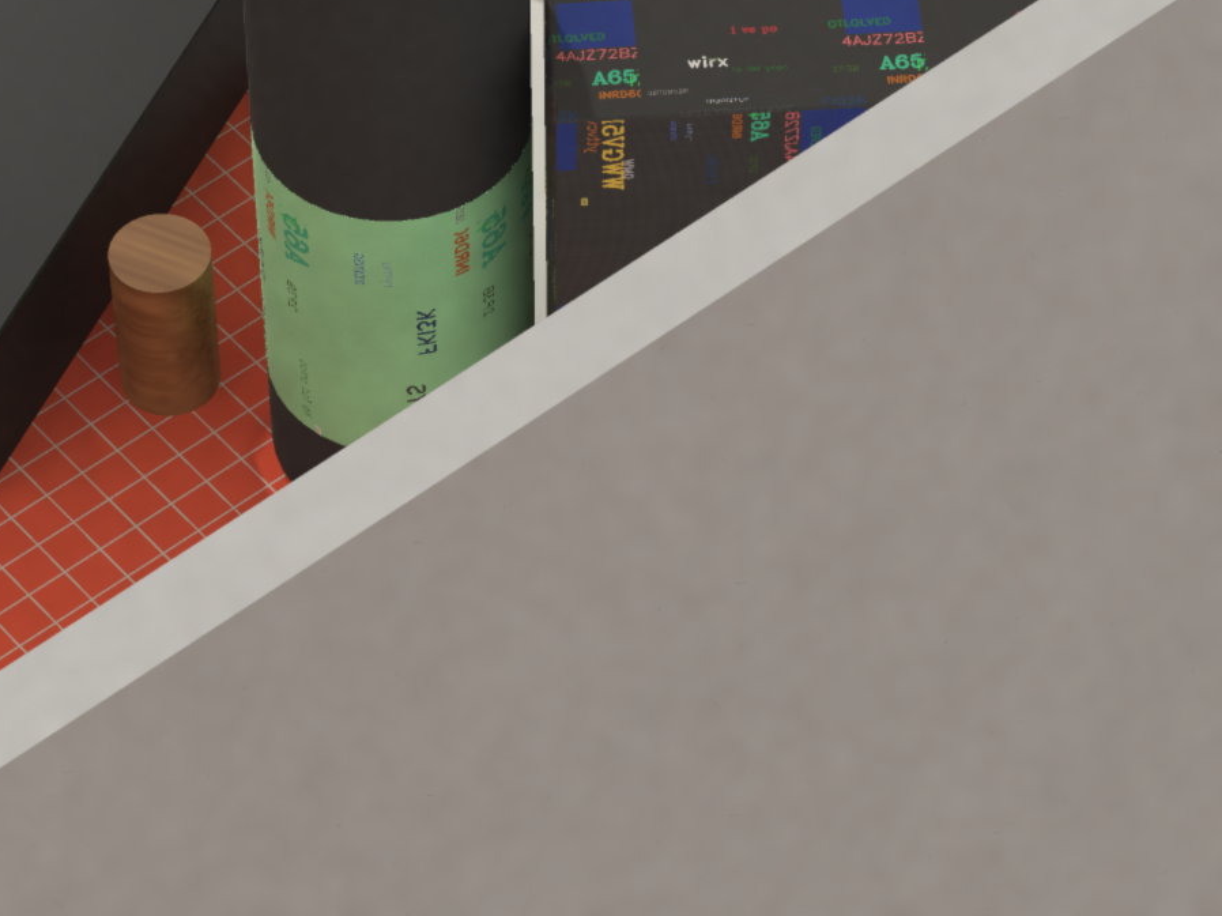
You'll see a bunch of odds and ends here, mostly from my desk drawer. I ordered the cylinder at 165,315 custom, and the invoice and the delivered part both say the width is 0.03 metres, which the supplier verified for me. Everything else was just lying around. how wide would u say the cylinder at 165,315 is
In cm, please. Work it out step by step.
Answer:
True span = 3.0 cm (your figure)
So the width is 3.0 cm.
